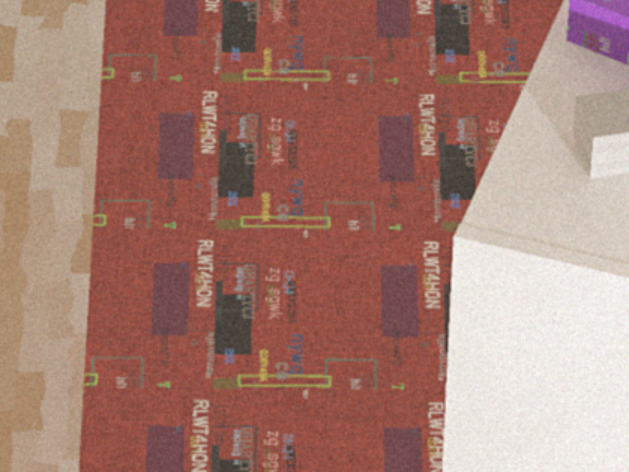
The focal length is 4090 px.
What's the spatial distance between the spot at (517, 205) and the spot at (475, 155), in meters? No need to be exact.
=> 0.9
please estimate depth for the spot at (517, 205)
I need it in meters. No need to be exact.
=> 2.7
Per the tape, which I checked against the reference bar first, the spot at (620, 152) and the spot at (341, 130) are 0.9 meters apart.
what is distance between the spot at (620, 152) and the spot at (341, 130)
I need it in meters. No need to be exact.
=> 0.9
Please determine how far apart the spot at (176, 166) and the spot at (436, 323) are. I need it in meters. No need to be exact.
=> 0.3
